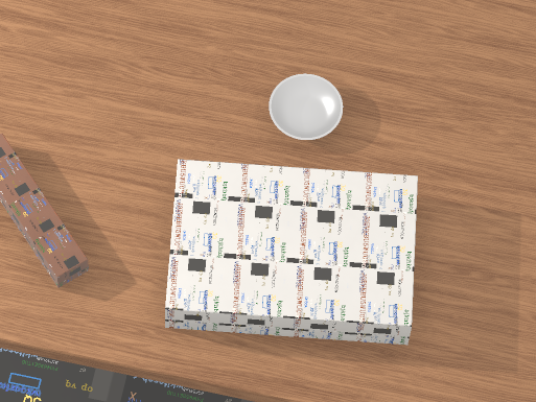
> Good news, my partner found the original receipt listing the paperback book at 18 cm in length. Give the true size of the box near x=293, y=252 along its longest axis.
I'd say 30 cm.
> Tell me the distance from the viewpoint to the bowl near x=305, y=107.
342 cm, roughly.
